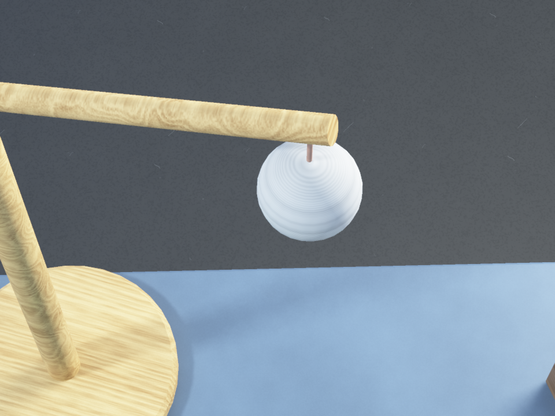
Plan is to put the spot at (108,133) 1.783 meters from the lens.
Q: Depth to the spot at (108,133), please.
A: The spot at (108,133) sits about 1.8 meters away.
